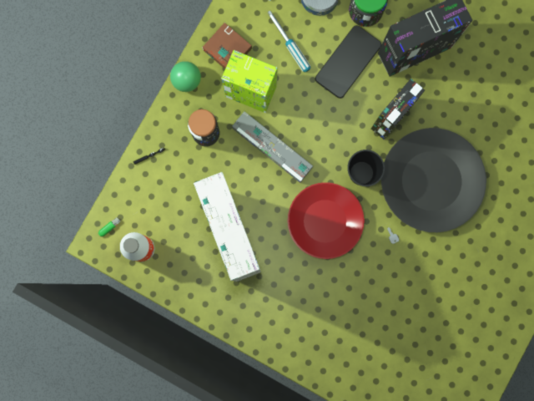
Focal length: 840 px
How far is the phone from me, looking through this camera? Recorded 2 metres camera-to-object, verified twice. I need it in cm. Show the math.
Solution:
Depth = 200.0 cm (from the question)
So the depth is 200.0 cm.
